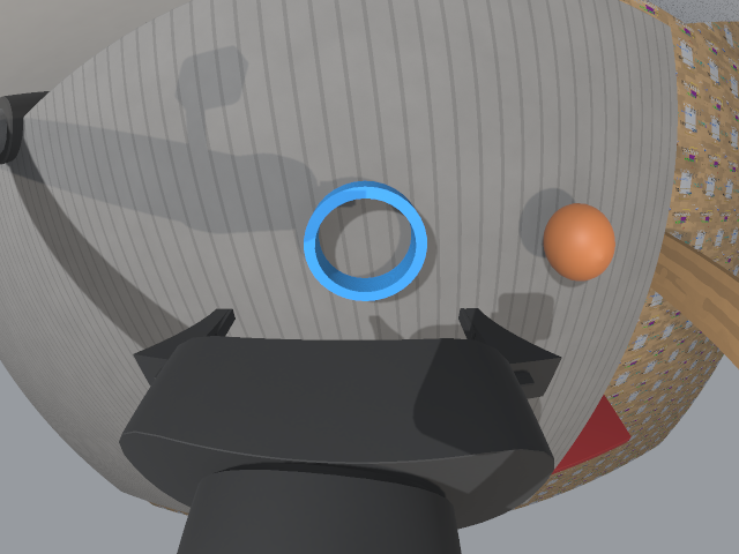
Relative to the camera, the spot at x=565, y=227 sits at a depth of 199 mm.
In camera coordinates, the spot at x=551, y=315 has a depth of 293 mm.
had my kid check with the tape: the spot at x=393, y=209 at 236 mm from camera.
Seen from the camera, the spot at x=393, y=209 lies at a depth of 236 mm.
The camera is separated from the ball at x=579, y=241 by 190 mm.
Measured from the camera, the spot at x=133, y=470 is 520 mm away.
